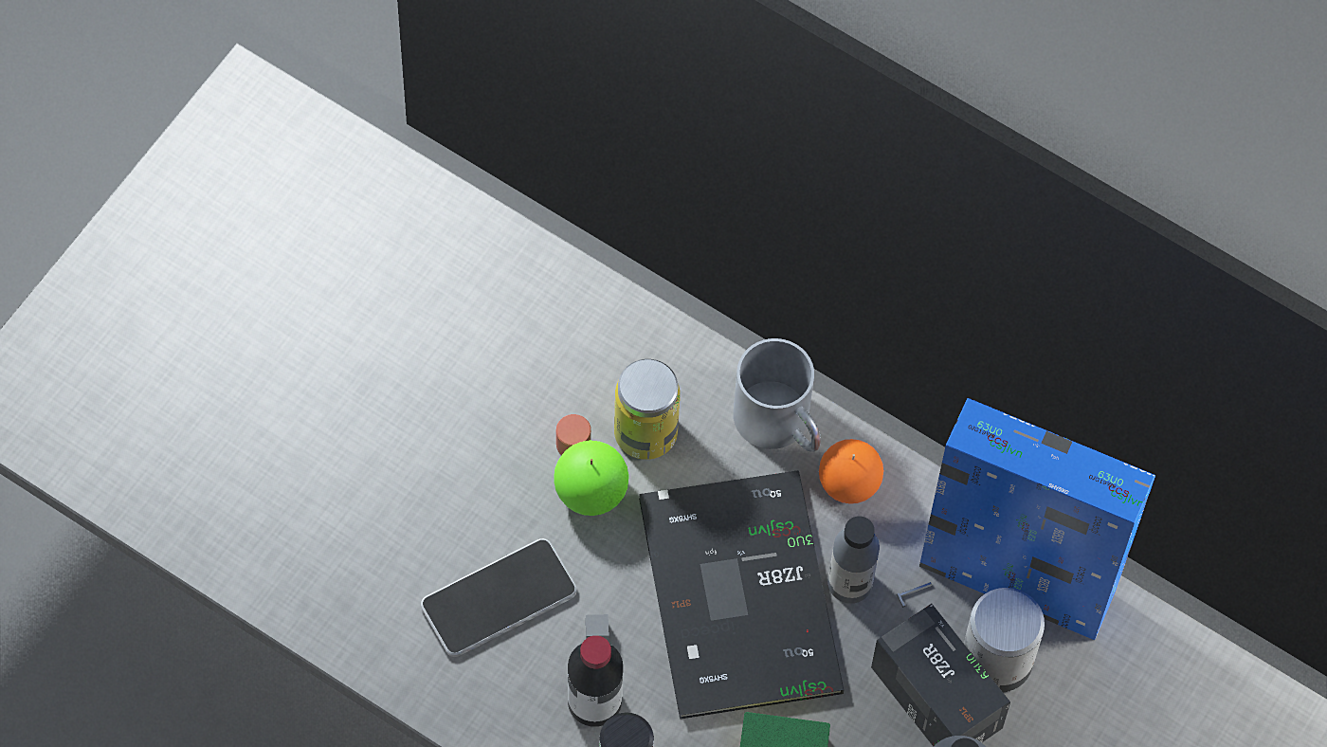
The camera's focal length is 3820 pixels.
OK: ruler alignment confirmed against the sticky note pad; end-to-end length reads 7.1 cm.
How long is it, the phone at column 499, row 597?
roughly 15 cm
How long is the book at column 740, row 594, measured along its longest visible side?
roughly 25 cm
